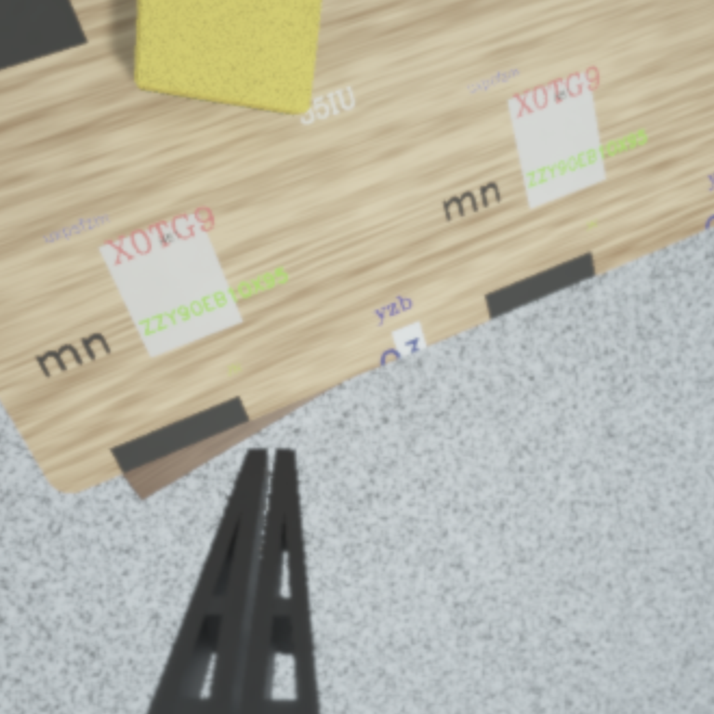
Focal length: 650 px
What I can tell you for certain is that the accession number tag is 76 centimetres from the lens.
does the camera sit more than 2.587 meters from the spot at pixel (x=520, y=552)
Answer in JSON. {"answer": false}
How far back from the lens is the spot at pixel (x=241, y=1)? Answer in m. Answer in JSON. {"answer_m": 0.323}
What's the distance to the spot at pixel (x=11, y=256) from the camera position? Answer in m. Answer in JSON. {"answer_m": 0.364}
